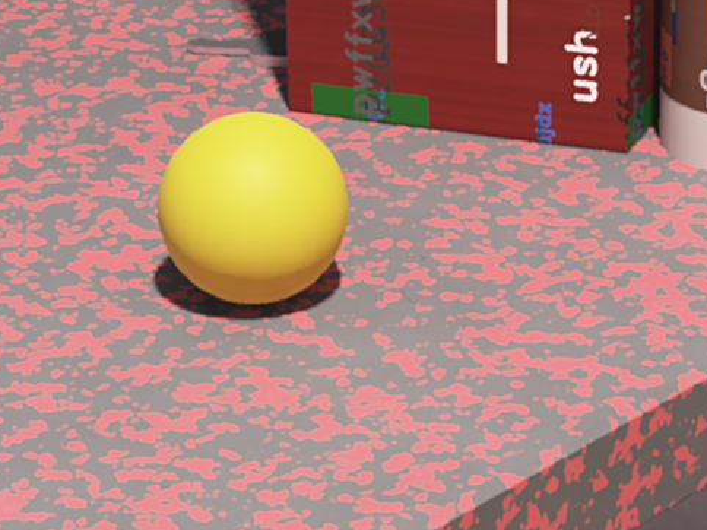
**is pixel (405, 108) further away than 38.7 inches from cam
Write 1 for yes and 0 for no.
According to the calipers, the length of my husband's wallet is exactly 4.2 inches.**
0

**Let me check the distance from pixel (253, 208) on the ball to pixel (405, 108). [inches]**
5.2 inches

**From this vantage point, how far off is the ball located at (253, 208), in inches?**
27.6 inches

